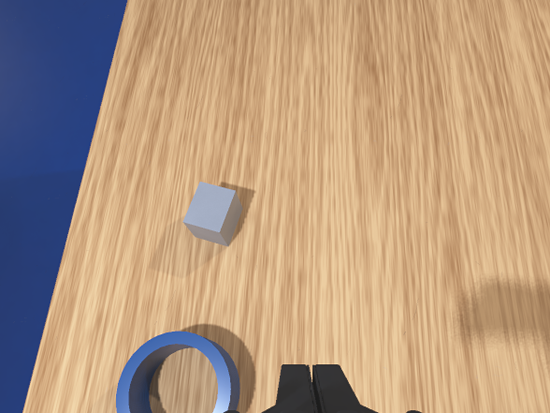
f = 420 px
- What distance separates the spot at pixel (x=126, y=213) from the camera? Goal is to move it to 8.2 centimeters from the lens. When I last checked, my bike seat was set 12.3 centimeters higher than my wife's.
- 47.2 centimeters
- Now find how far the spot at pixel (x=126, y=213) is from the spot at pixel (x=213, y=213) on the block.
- 12.2 centimeters
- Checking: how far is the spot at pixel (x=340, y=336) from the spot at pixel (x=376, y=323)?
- 3.8 centimeters
